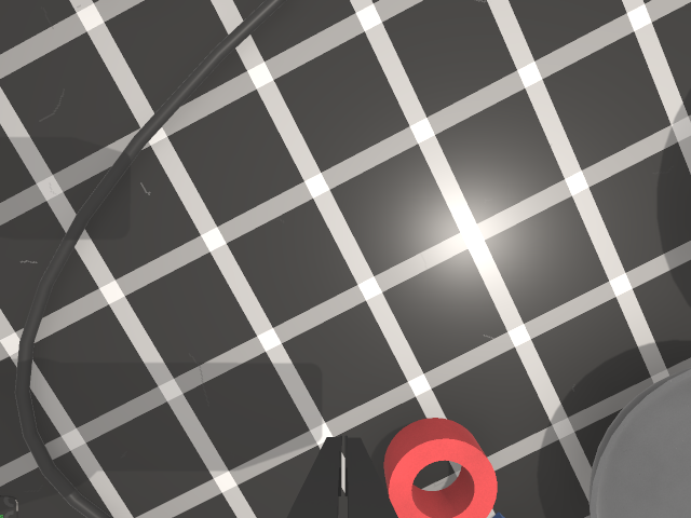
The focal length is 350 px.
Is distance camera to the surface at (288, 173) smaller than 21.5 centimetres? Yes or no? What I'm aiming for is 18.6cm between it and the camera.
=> yes
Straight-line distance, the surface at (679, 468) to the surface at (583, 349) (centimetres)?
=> 8.8
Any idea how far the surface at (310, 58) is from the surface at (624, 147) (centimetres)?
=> 16.6
